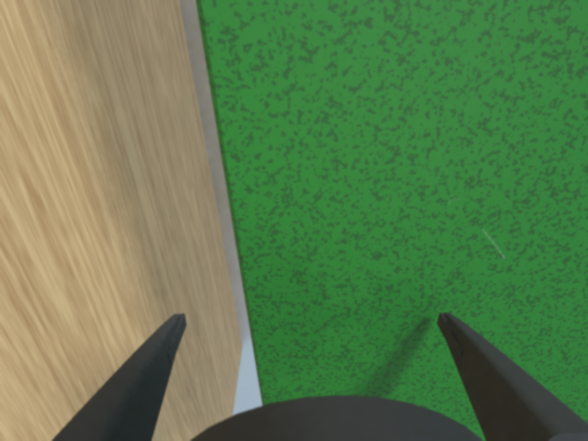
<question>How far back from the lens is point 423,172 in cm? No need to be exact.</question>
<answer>12 cm</answer>
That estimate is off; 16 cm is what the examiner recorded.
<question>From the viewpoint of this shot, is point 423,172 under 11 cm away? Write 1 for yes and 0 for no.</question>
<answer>0</answer>
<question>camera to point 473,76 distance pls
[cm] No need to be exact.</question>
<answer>14 cm</answer>
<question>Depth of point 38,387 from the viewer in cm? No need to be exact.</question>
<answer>40 cm</answer>
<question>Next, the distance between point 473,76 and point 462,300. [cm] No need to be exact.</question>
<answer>12 cm</answer>
